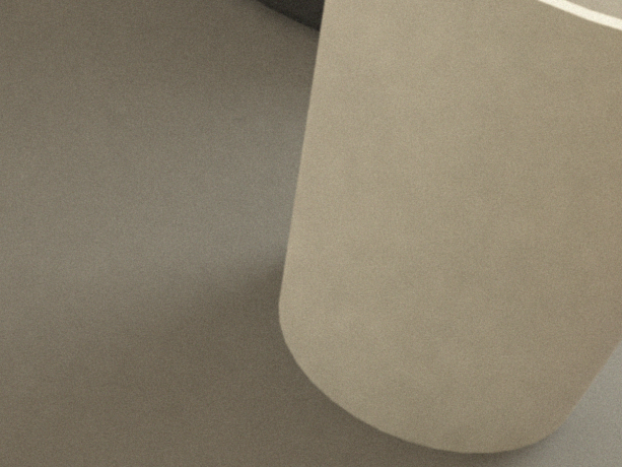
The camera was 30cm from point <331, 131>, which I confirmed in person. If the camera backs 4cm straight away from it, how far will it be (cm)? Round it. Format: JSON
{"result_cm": 34}
